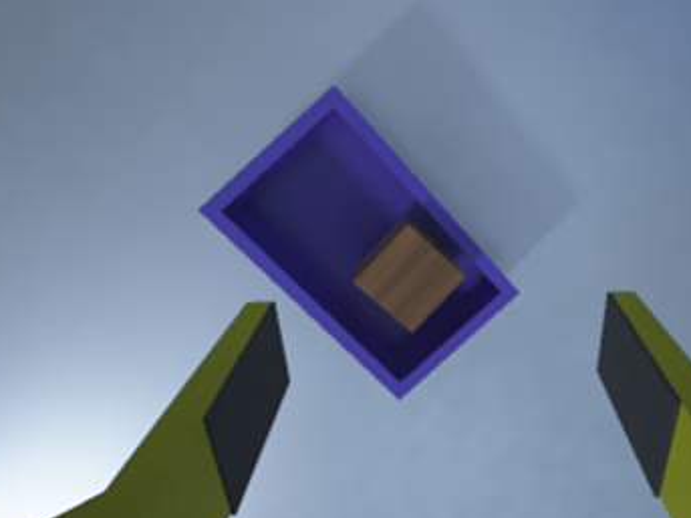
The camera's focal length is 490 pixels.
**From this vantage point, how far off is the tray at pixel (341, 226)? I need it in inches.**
9

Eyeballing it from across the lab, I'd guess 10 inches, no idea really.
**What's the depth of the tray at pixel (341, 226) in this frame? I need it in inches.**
9

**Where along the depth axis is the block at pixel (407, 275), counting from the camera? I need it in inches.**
8

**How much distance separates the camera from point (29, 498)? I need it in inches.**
11

